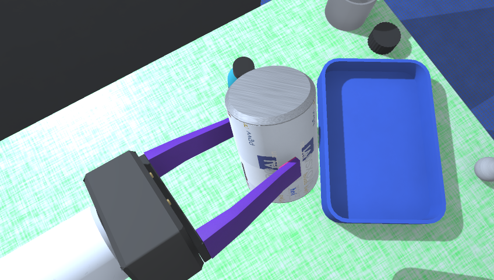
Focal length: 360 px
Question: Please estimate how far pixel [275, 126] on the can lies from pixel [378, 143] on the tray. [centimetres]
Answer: 38.8

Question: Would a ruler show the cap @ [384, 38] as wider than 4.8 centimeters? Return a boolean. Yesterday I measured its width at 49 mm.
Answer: True

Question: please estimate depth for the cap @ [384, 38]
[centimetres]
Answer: 63

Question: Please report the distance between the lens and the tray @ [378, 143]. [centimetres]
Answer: 60.7

